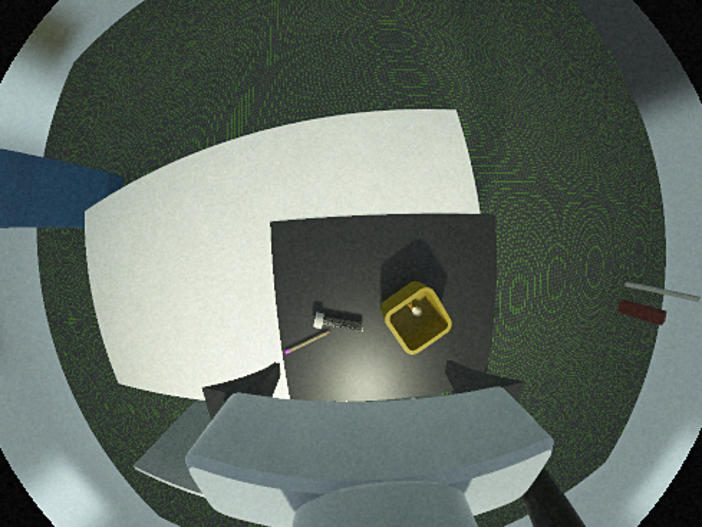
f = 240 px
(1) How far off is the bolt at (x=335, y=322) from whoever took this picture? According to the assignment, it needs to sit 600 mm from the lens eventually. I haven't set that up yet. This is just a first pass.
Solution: 456 mm
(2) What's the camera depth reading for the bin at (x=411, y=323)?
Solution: 473 mm
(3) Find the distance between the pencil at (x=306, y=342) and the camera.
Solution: 472 mm
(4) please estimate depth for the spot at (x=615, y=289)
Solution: 1317 mm
